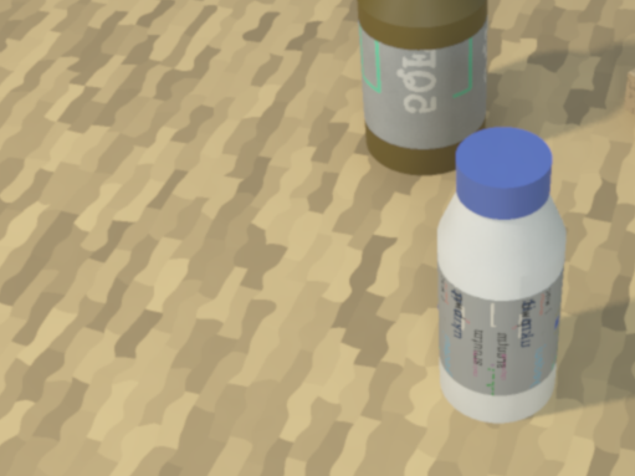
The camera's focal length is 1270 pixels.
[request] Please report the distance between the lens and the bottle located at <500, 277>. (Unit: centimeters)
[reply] 40.2 centimetres.
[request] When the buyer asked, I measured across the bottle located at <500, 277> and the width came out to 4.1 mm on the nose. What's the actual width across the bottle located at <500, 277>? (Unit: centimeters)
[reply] I think there's been a mix-up: it looks like 4.1 centimetres, not 4.1 mm.
